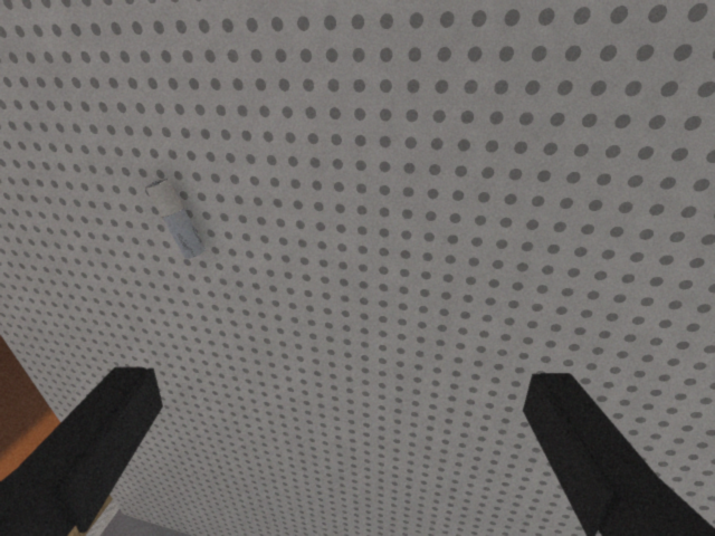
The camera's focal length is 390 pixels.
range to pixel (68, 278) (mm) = 322
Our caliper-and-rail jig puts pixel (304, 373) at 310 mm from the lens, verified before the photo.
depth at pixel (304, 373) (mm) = 310
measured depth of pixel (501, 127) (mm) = 181
